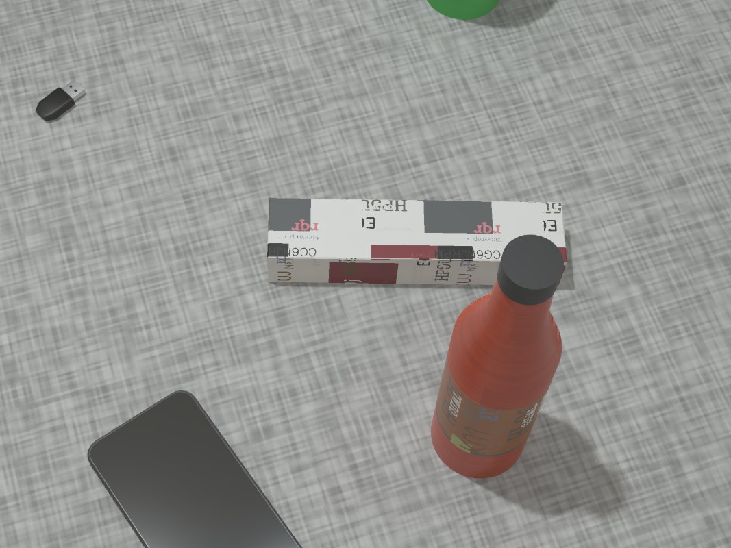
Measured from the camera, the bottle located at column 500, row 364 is 69.9cm away.
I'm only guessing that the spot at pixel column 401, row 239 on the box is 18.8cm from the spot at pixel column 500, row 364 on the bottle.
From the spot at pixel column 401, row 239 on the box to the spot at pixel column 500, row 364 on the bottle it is 19.2cm.
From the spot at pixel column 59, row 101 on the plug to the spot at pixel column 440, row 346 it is 32.2cm.
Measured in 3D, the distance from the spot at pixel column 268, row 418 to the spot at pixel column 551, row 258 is 27.2cm.
